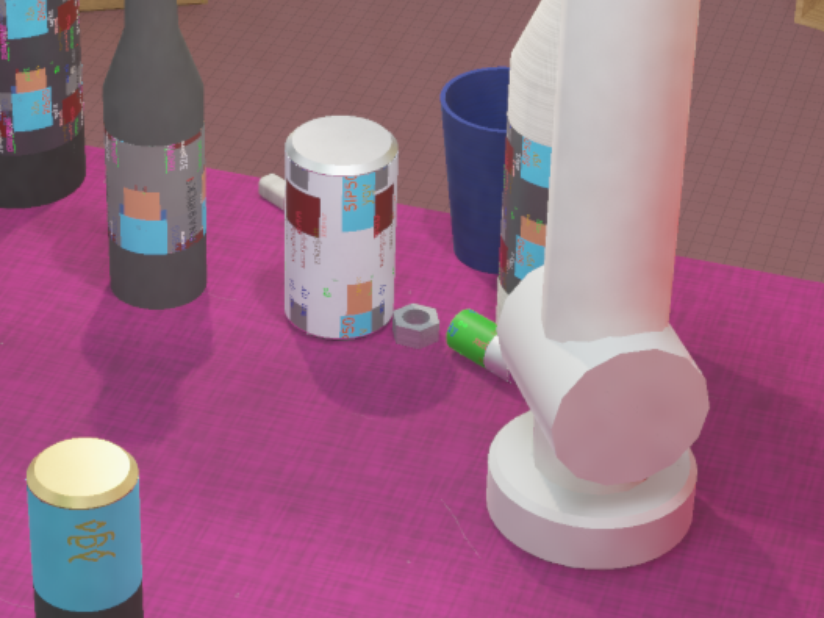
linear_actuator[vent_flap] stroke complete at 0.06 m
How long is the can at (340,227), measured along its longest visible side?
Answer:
~0.13 m.
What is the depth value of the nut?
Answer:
~1.53 m.
